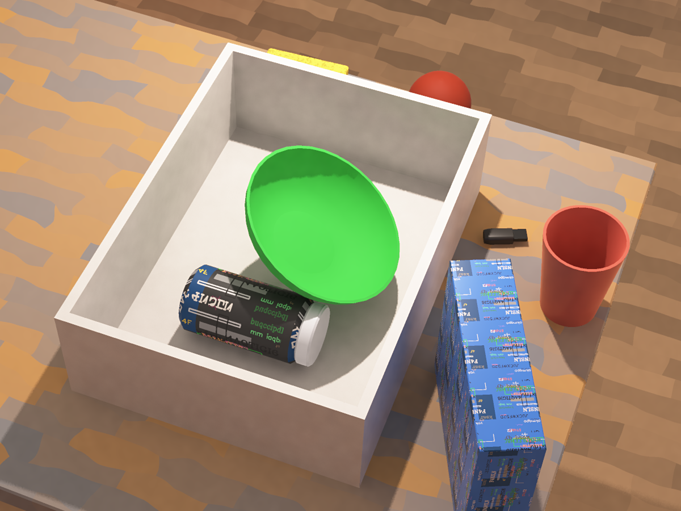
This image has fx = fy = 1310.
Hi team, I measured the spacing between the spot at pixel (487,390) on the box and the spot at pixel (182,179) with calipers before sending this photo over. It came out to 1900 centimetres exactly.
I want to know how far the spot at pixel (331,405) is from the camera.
It's 113.9 centimetres away.
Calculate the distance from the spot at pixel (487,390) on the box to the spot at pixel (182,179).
1900 centimetres can't be right. It looks like about 45.4 centimetres.
